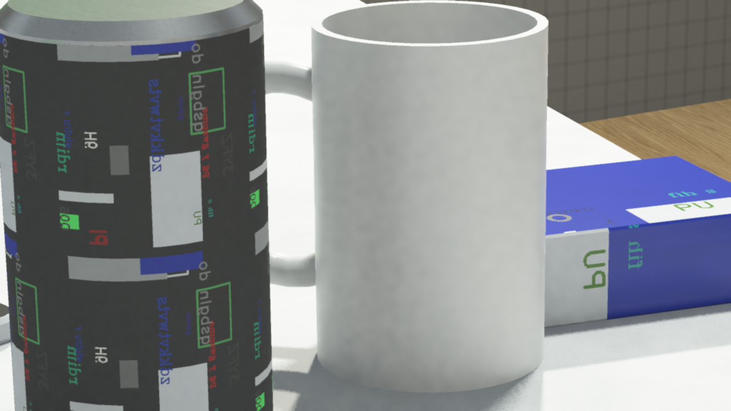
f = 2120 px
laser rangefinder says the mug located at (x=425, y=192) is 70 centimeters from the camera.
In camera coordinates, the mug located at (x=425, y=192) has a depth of 70 centimeters.
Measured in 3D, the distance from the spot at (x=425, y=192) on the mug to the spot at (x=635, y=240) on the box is 12 centimeters.
